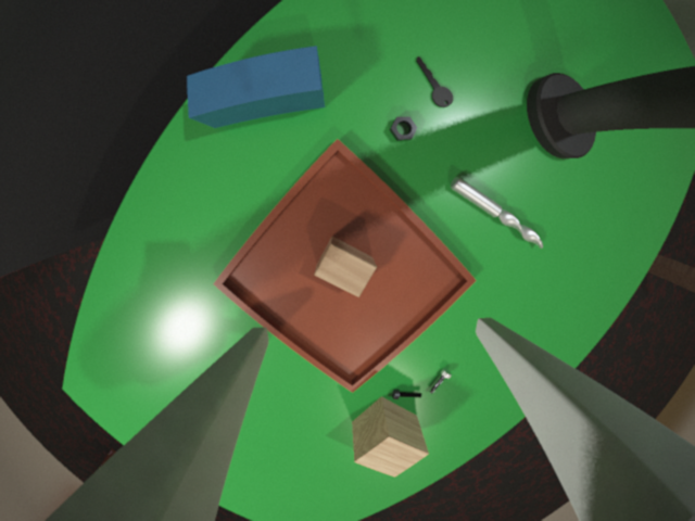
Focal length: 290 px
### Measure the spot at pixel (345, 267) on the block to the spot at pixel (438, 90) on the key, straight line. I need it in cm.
17.2 cm

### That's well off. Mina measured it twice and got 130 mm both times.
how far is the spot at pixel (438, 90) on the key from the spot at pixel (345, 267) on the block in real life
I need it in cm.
13 cm

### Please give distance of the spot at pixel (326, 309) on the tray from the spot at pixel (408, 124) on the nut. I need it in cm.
13.5 cm

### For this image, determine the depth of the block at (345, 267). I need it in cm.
16.8 cm

